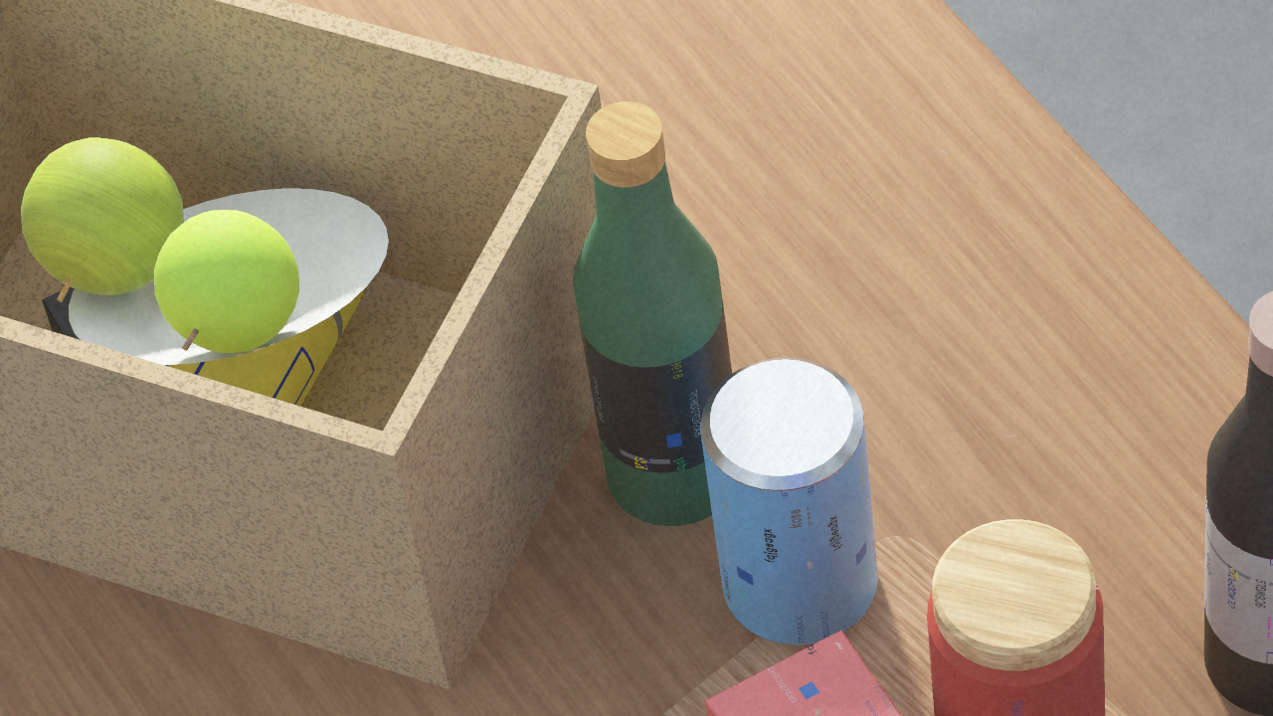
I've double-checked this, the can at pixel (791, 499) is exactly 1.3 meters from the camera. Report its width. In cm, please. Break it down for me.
Distance from the camera = 130.0 cm (from the question)
Opposite edges: (711, 508), (870, 494)
Apparent size = sqrt((870 - 711)^2 + (508 - 494)^2) = 160 px
Focal length ≈ 4450 px
Real size = distance from the camera * apparent size / focal length = 130.0 * 160 / 4450 = 4.7 cm
